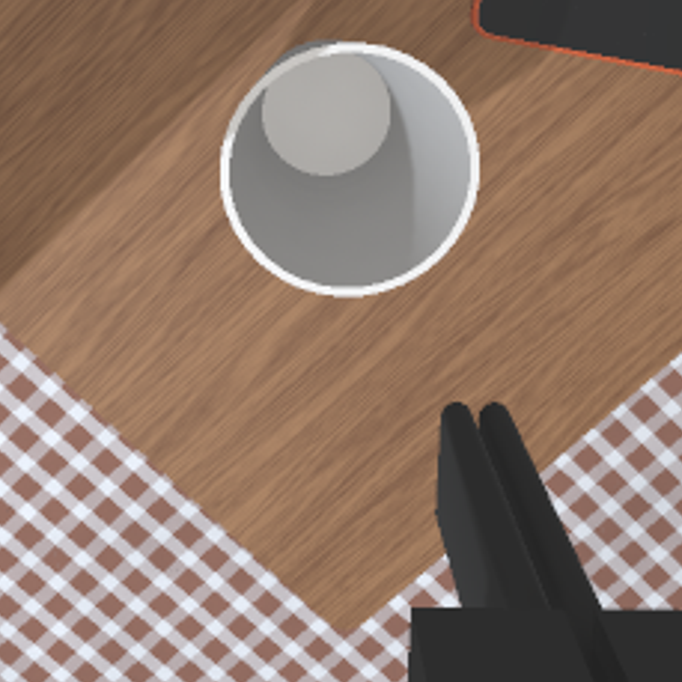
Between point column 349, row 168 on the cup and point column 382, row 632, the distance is 22.8 centimetres.
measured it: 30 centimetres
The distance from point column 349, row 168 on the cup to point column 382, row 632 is 30 centimetres.
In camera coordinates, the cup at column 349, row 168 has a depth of 64.9 centimetres.
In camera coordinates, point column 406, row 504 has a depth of 73.5 centimetres.
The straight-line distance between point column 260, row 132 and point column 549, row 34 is 16.5 centimetres.
